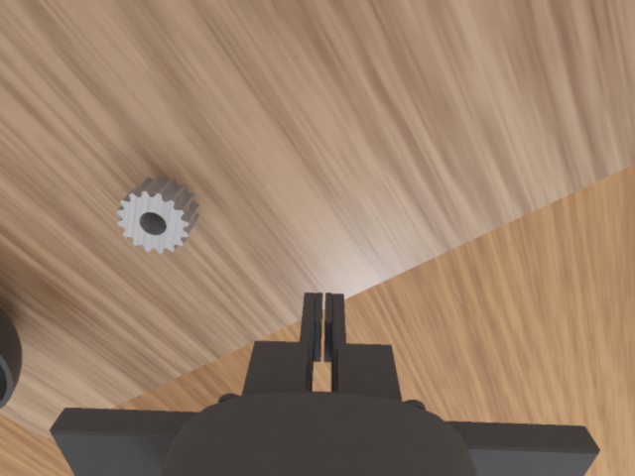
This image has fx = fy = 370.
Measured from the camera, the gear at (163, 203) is 15.2 centimeters away.
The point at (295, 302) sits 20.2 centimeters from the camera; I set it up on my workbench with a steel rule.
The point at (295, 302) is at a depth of 20.2 centimeters.
